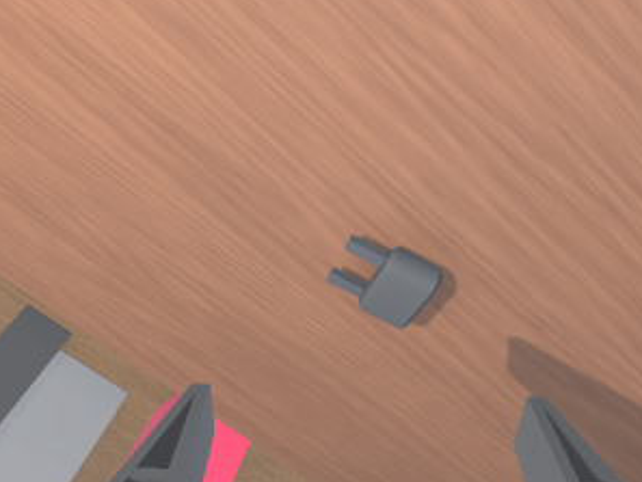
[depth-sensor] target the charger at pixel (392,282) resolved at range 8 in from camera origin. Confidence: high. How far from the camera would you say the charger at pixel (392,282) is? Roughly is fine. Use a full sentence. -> The camera is separated from the charger at pixel (392,282) by 8 in.
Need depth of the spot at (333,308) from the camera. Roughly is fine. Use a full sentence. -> The range from the camera to the spot at (333,308) is 10 in.
